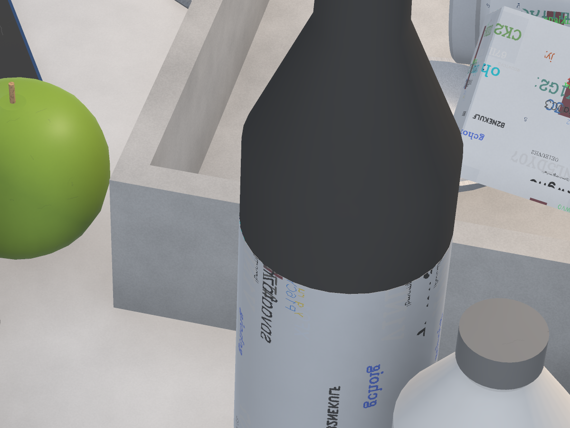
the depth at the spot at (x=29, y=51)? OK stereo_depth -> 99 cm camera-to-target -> 99 cm
